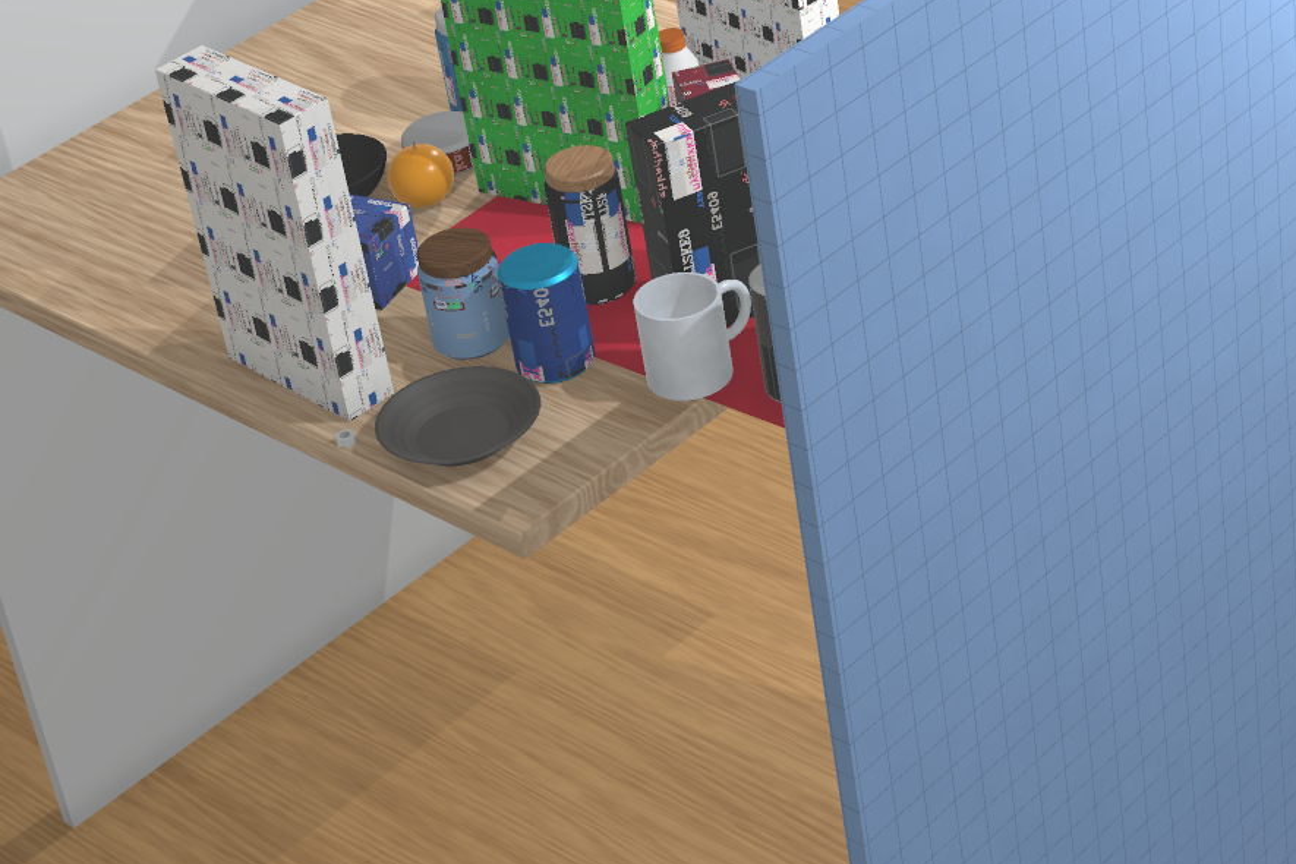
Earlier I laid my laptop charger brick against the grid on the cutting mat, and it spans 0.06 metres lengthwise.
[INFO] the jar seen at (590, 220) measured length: 0.15 metres.
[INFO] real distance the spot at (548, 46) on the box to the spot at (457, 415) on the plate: 0.4 metres.
